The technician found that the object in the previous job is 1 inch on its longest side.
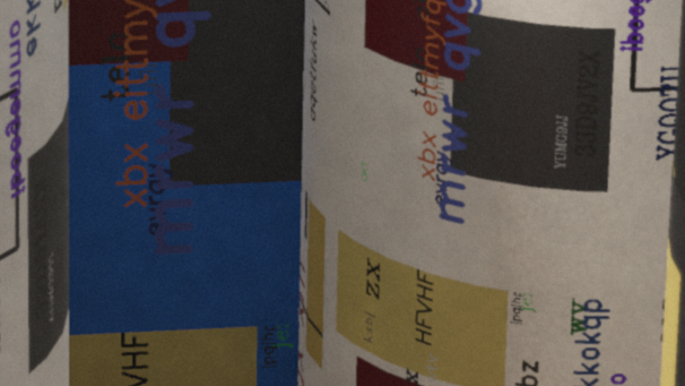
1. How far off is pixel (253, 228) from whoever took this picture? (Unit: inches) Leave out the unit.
26.8
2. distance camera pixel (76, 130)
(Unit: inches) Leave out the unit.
26.4
